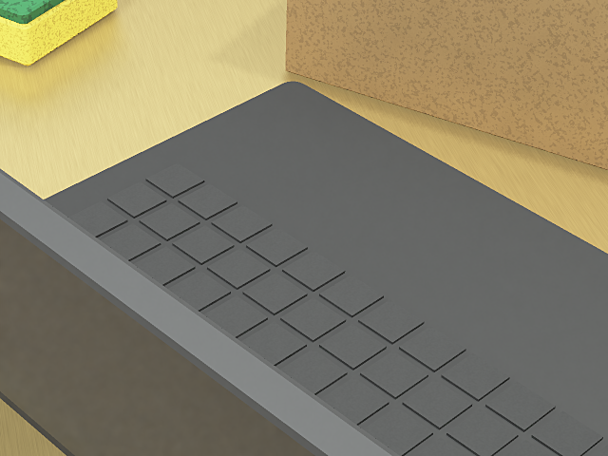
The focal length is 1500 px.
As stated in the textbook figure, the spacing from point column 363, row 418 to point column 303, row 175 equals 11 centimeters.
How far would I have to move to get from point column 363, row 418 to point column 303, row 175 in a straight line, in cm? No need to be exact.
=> 11
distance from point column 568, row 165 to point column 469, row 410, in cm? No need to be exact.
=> 14
